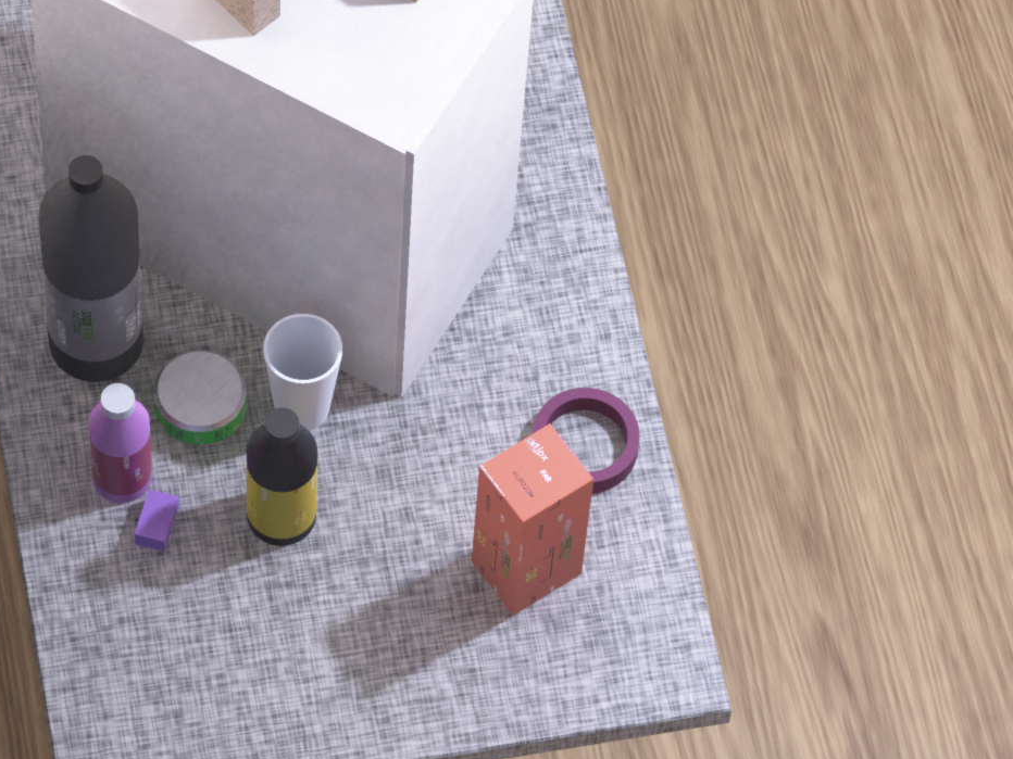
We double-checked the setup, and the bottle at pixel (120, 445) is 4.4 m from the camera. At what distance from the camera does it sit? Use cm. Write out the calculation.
Distance from the camera ~ 440.0 cm (given)
So the depth is 440.0 cm.
